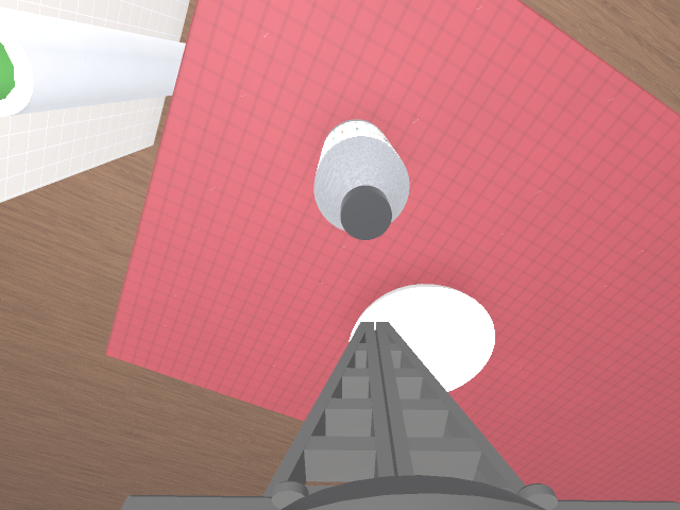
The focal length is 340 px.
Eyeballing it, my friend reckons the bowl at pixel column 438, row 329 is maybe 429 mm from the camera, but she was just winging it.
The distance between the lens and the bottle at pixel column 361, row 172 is 216 mm.
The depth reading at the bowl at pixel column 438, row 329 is 455 mm.
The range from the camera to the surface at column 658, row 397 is 519 mm.
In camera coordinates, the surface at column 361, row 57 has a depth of 314 mm.
